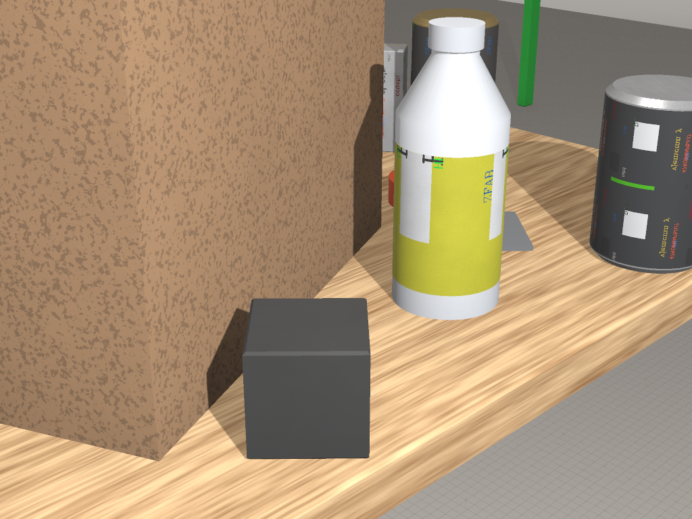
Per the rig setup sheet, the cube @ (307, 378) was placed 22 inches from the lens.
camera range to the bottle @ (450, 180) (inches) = 28
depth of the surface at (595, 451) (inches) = 85
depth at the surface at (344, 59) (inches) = 30
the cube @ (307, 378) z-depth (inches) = 22
